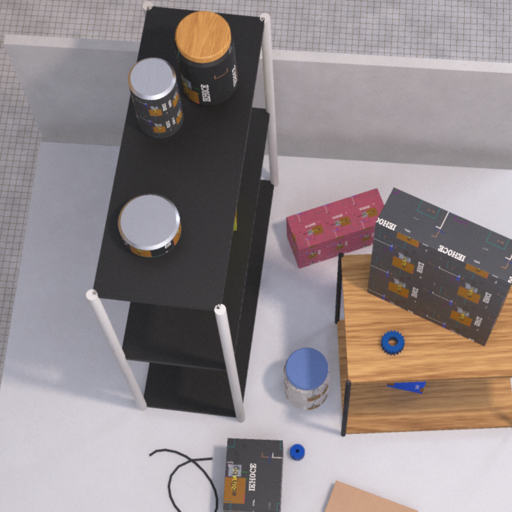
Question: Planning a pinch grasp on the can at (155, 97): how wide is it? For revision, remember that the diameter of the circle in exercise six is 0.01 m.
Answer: 0.06 m

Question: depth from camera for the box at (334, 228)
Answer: 2.35 m

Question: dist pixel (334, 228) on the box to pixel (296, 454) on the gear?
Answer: 0.41 m

